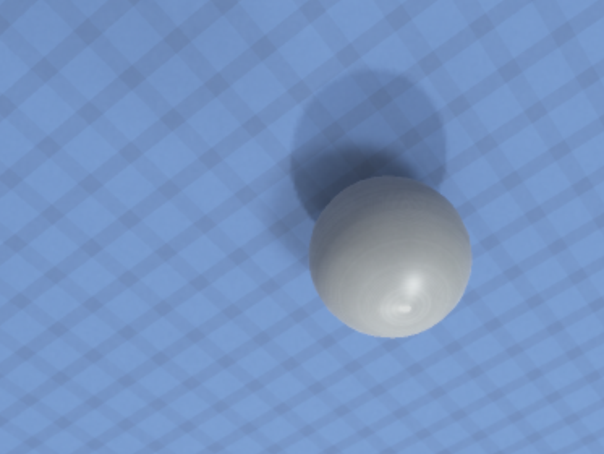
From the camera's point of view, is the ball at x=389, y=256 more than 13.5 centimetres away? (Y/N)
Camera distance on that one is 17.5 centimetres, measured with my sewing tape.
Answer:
Y.
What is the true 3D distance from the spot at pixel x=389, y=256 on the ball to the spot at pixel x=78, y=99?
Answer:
About 8.8 centimetres.
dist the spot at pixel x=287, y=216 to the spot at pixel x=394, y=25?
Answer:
About 6.1 centimetres.
